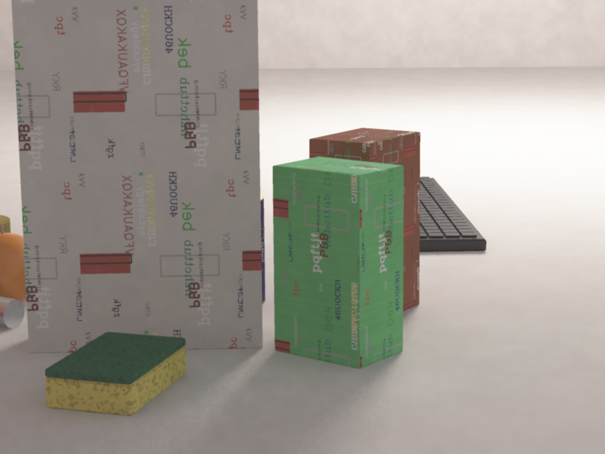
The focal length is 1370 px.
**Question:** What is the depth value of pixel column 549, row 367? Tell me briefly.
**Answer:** I'd estimate 112.5 centimetres.

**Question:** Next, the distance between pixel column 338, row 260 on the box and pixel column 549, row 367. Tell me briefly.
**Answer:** 19.4 centimetres

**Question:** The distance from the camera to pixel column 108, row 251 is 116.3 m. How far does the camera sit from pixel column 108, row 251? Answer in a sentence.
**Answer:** About 116.3 centimetres, going by the photo. Is 116.3 m a typo?

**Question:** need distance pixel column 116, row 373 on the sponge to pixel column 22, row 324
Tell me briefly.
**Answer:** 28 centimetres or so.

